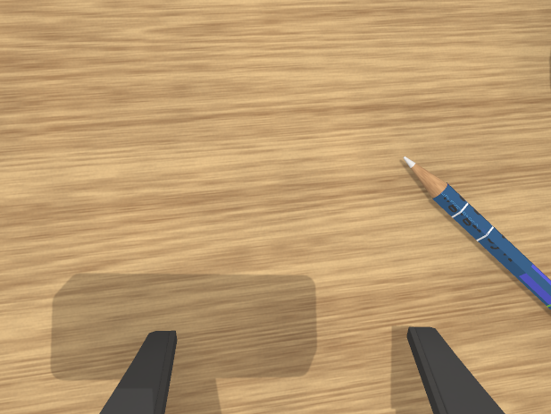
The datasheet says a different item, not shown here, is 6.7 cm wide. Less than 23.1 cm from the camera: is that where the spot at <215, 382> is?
Yes

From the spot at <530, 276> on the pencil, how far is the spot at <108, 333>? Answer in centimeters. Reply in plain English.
I get 13.4 cm.

